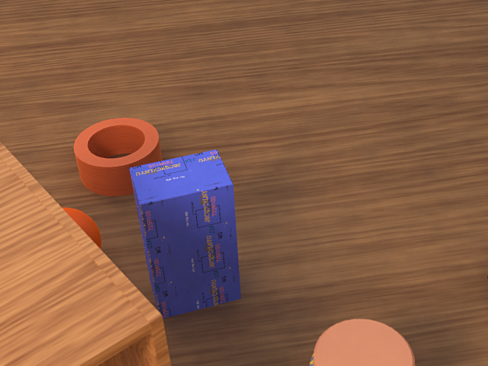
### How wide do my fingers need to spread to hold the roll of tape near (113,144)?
4 inches

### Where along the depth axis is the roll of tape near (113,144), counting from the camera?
38 inches

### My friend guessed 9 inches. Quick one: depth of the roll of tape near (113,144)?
38 inches

